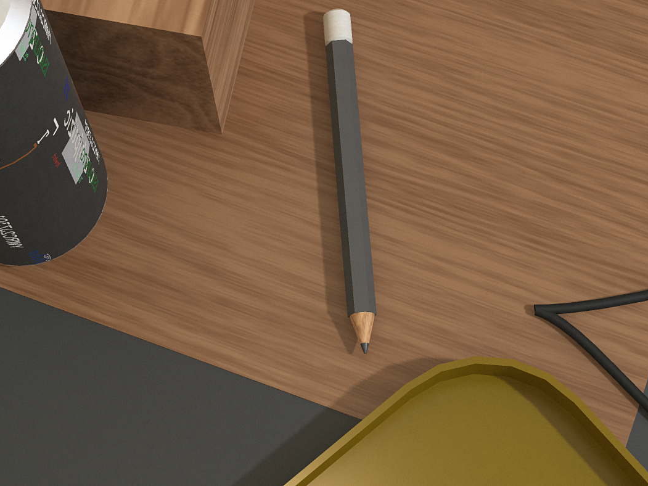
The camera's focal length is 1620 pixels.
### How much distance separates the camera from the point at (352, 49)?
approx. 53.6 cm

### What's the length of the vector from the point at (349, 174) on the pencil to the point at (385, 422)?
approx. 8 cm

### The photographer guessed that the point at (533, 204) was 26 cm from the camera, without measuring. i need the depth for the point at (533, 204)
approx. 52.1 cm

